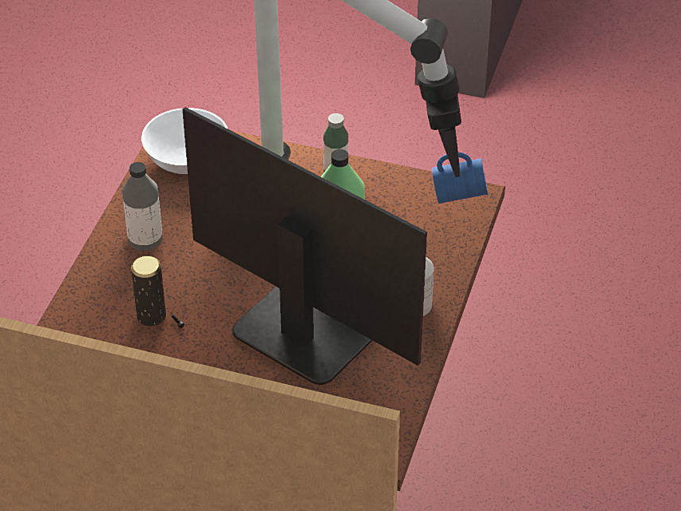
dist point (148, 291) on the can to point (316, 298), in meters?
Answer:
0.3
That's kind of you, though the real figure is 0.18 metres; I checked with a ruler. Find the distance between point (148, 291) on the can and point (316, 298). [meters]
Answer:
0.18
